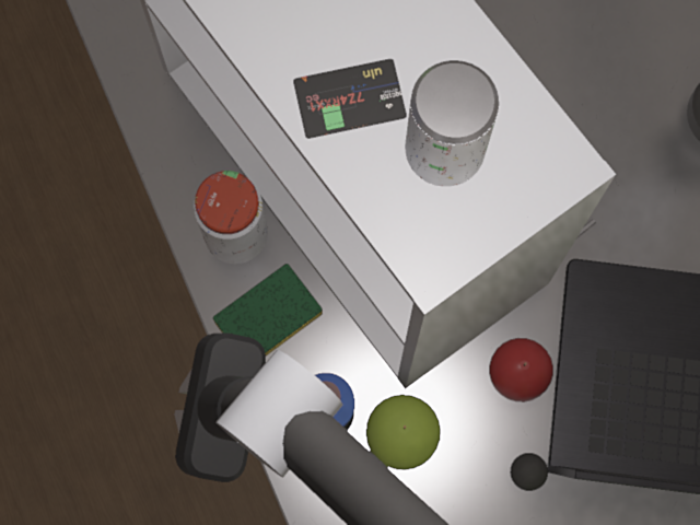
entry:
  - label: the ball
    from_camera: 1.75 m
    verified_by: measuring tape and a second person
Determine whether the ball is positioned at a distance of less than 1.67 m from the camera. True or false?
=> False
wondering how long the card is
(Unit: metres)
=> About 0.1 m
